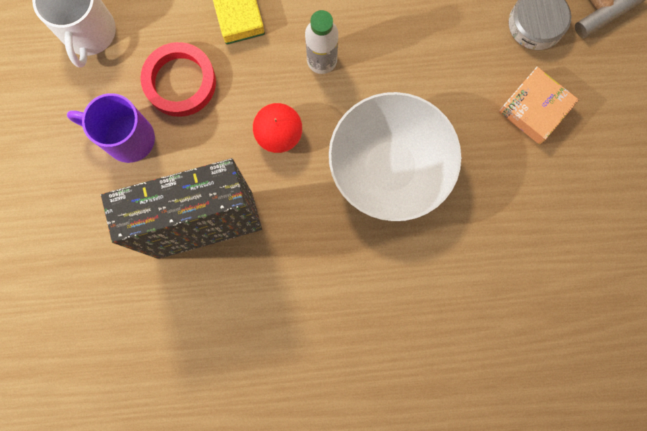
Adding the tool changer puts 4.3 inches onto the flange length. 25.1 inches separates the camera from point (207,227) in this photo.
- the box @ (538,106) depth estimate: 29.3 inches
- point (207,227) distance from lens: 25.1 inches
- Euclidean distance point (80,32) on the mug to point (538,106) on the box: 20.5 inches
